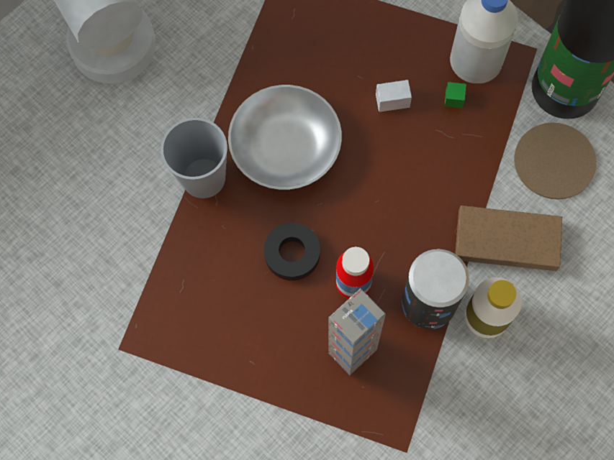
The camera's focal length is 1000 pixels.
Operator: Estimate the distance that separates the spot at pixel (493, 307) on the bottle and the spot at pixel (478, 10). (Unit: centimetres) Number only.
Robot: 35.2
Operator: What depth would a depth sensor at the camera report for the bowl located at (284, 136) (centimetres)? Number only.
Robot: 127.8
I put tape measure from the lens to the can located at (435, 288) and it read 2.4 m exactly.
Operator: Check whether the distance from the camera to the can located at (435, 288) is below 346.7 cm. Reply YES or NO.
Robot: YES
